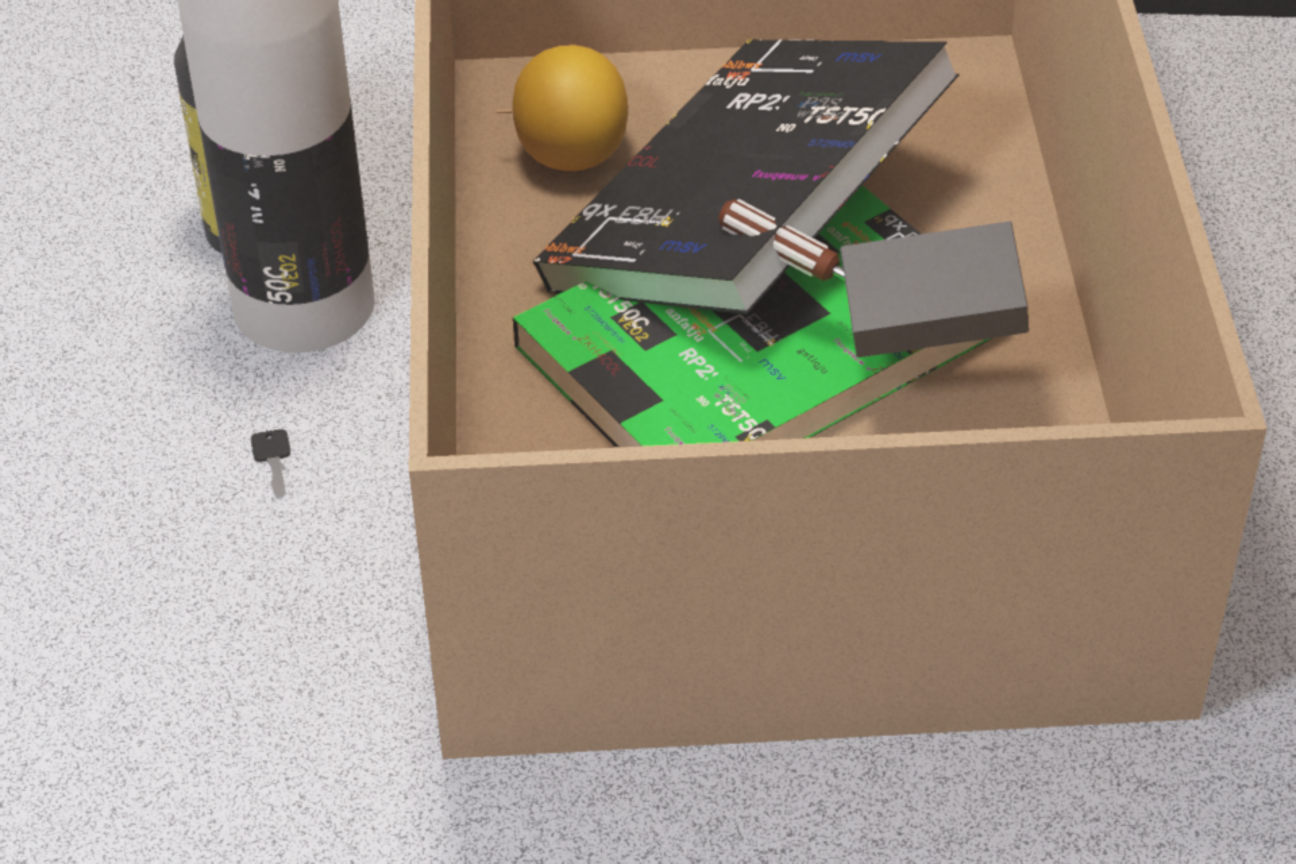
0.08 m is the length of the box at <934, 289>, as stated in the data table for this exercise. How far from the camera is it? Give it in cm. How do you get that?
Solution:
Actual size ≈ 8.0 cm (your figure)
Endpoints: (847, 302), (1021, 276)
Size in the image = sqrt((1021 - 847)^2 + (302 - 276)^2) = 176 px
Focal length ≈ 2550 px
Distance from the camera = focal length * actual size / size in the image = 2550 * 8.0 / 176 = 115.9 cm
